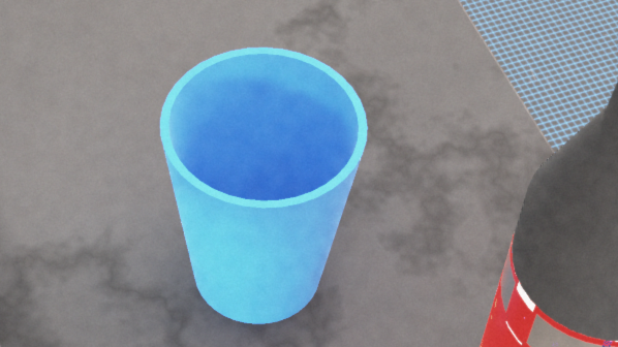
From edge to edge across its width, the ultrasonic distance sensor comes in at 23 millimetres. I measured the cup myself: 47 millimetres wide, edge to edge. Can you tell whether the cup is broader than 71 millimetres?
no

